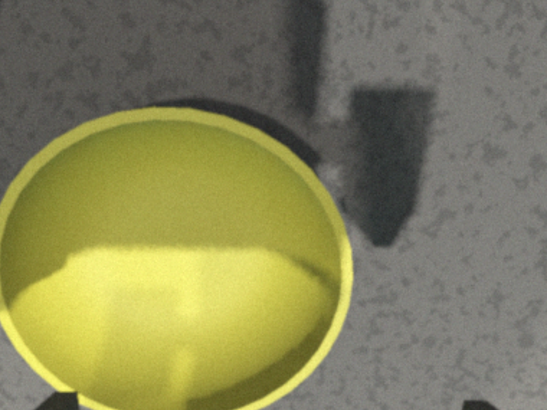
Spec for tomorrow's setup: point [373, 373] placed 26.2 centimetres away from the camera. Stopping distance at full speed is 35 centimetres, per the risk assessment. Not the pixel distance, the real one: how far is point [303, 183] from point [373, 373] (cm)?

Close to 9.3 centimetres.

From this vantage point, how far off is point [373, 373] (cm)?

Approximately 19.3 centimetres.

